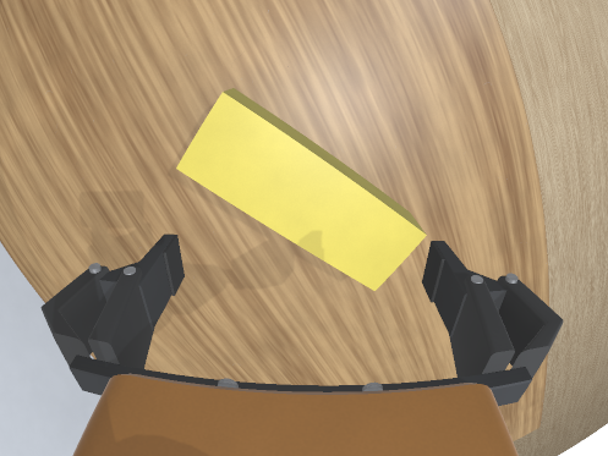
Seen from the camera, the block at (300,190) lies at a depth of 8.6 inches.
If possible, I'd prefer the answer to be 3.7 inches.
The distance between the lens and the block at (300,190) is 8.6 inches.
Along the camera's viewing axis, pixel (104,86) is 8.5 inches out.
